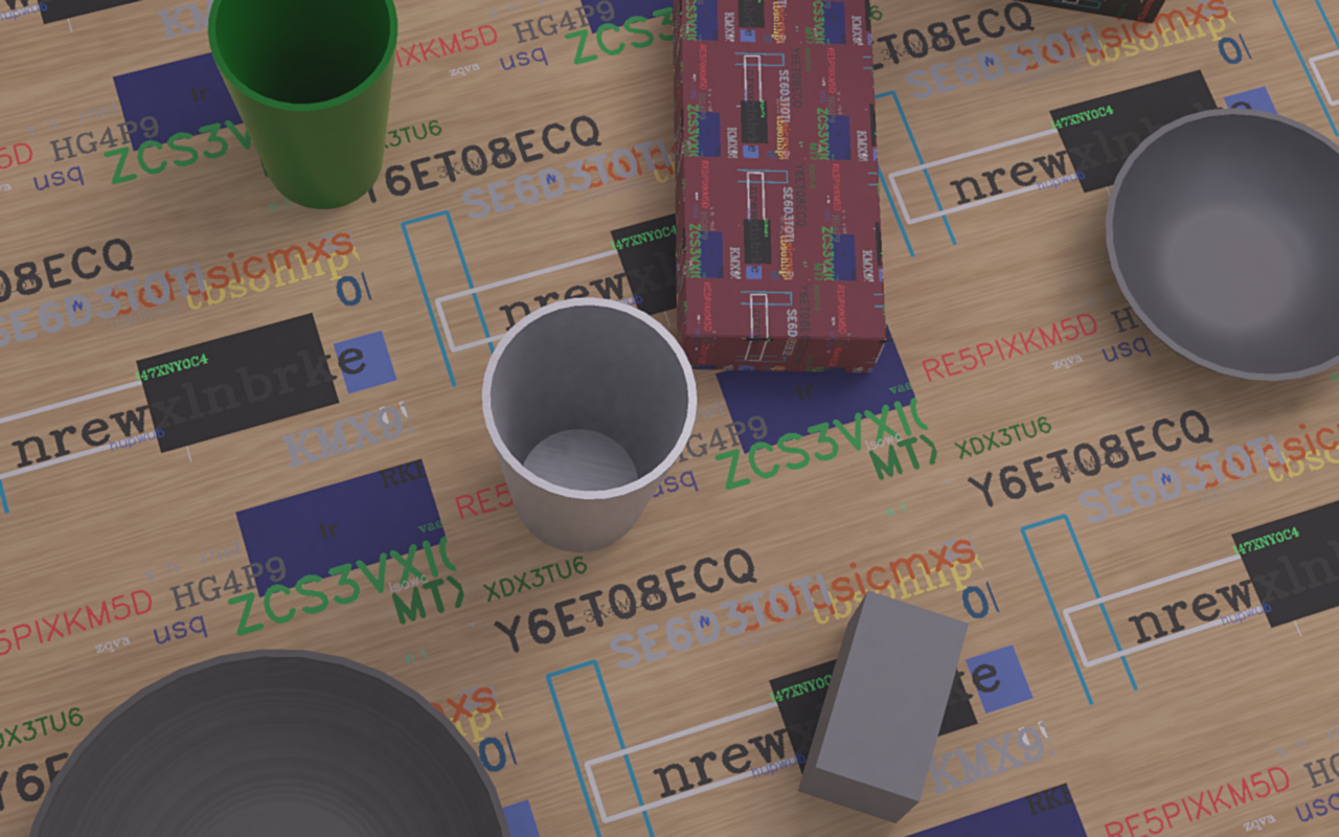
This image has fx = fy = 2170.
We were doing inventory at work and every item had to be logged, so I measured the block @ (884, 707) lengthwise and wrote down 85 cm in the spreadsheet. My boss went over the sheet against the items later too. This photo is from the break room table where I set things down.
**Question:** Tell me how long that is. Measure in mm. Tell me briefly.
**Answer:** I think there's been a mix-up: it looks like 85 millimetres, not 85 cm.

